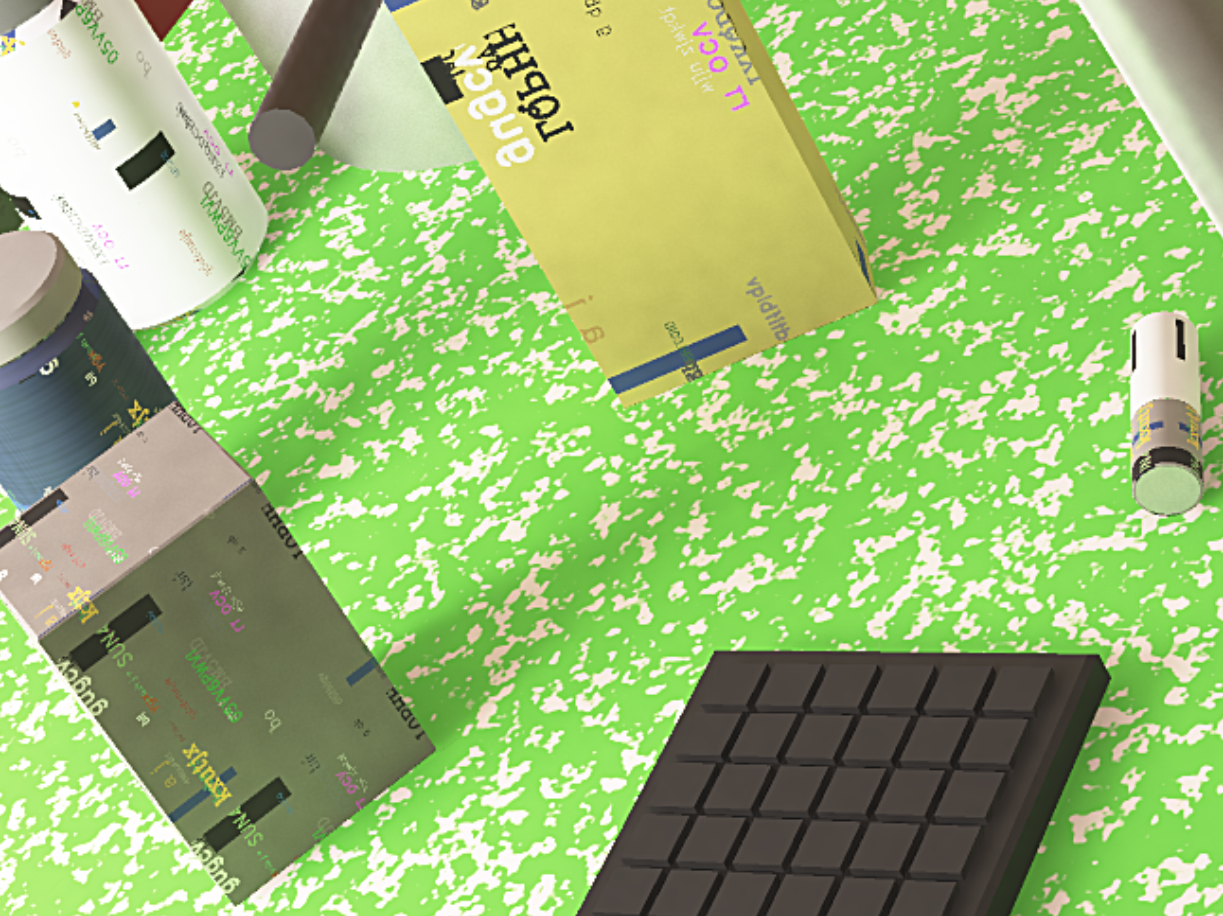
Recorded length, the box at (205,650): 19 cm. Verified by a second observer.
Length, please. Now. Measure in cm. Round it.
19 cm
